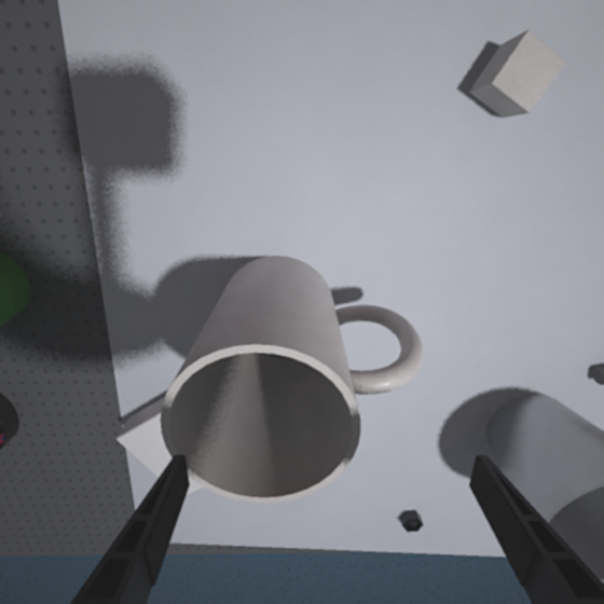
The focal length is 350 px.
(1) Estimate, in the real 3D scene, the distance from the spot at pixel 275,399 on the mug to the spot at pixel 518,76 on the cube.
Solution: ~20.3 cm
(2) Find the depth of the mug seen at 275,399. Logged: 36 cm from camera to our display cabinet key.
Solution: ~20.3 cm
